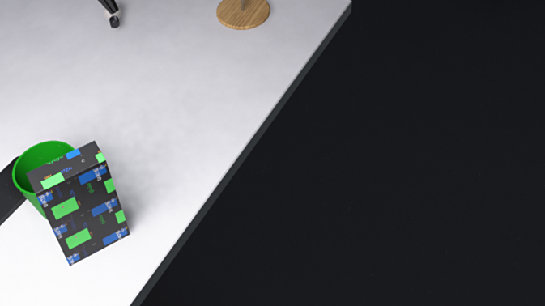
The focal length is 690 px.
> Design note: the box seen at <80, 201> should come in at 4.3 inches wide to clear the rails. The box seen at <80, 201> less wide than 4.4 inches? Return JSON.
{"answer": true}
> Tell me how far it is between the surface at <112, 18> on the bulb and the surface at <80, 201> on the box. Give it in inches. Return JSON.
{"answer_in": 18.2}
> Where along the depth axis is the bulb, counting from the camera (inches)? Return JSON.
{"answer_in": 48.7}
